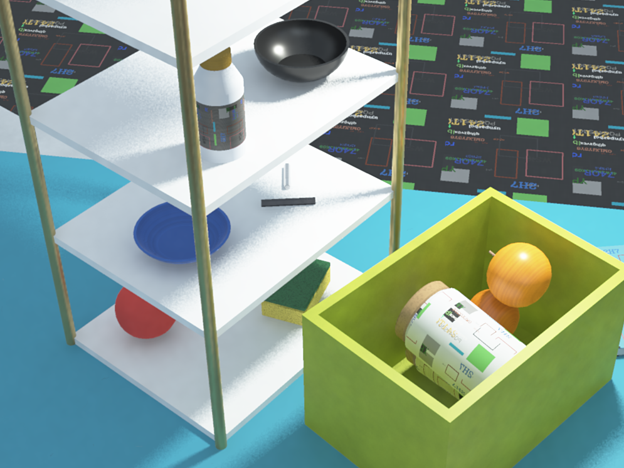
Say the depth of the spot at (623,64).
That's 303.9 cm.
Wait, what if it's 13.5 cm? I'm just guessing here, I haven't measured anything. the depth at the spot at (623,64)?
303.9 cm.
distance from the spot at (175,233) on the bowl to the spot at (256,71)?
My estimate is 19.9 cm.
